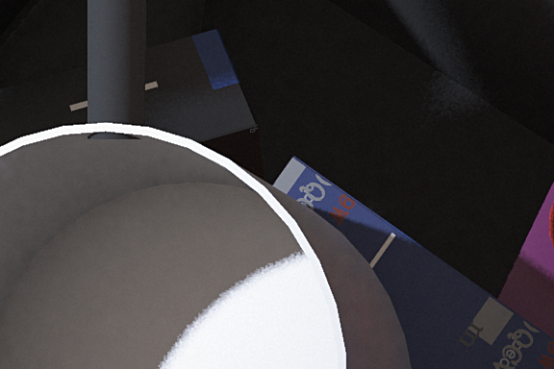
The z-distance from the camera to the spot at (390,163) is 125.4 cm.
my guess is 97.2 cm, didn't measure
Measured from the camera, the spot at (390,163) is 125.4 cm away.
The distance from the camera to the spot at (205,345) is 102.7 cm.
